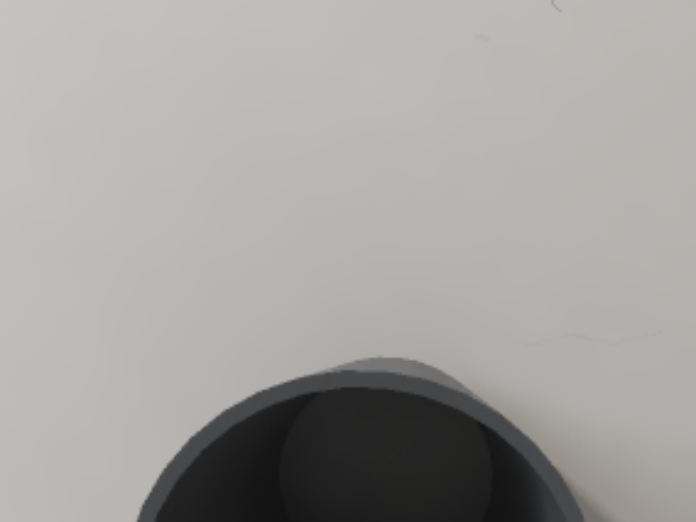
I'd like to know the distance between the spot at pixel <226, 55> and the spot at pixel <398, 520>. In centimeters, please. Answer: 12.4 centimeters
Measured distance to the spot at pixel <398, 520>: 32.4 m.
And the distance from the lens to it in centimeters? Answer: 32.4 m can't be right. It looks like about 32.4 centimeters.
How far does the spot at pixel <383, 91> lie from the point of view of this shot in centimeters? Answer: 32.1 centimeters
